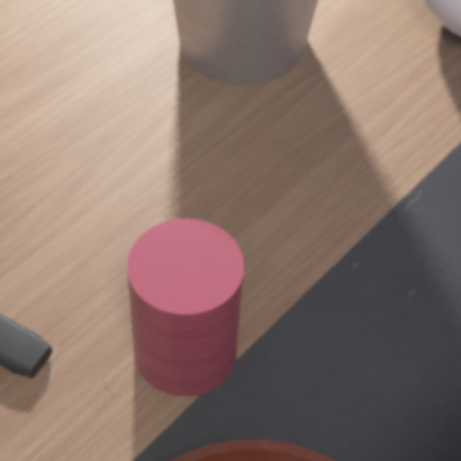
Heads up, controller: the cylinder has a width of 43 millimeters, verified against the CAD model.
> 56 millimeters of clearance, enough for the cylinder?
yes
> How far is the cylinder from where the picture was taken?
398 millimeters
